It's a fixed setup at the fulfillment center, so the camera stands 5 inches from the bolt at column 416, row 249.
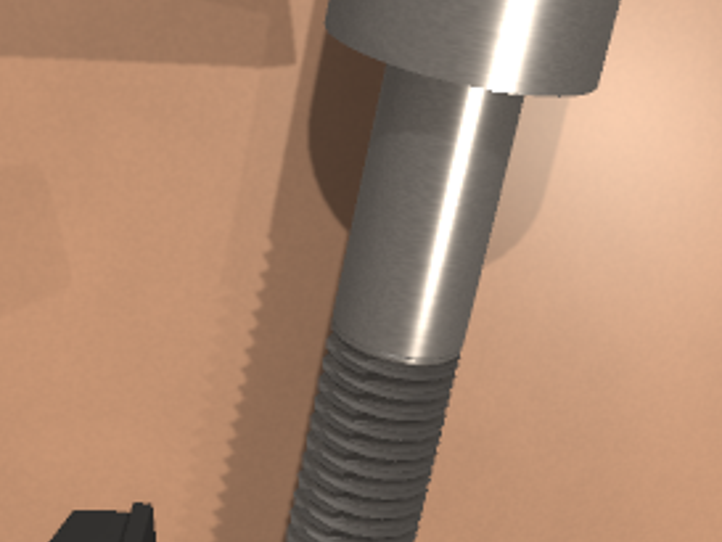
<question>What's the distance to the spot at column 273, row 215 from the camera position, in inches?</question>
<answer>5.7 inches</answer>
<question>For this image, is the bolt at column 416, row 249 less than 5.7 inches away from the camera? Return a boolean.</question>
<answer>true</answer>
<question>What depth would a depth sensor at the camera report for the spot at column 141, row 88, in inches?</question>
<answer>5.4 inches</answer>
